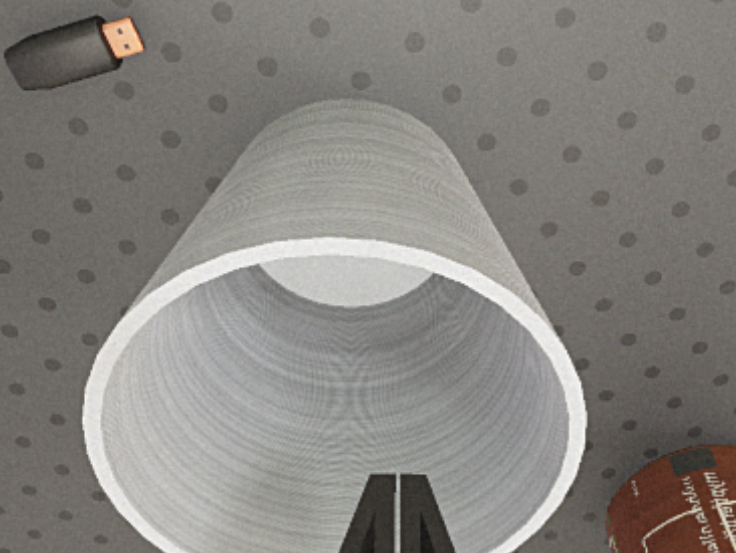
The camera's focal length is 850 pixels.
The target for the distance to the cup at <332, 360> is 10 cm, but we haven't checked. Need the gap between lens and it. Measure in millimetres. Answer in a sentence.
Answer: It's roughly 226 mm from the lens.
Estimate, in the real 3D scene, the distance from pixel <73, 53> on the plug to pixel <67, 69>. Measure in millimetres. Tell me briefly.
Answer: About 4 mm apart.
